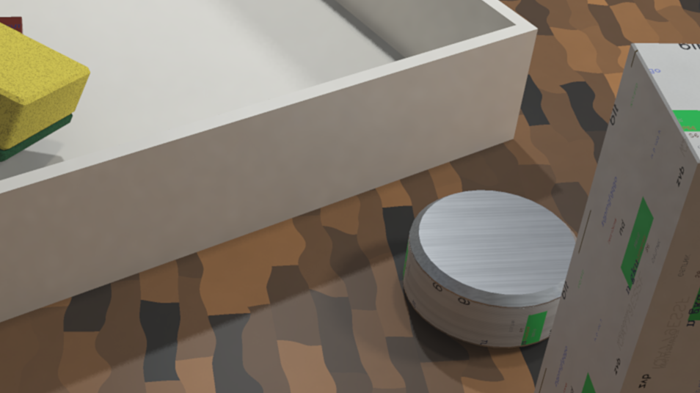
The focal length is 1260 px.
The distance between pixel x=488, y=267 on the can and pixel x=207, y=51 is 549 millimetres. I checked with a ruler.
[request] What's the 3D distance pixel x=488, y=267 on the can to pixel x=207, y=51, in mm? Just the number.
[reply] 549
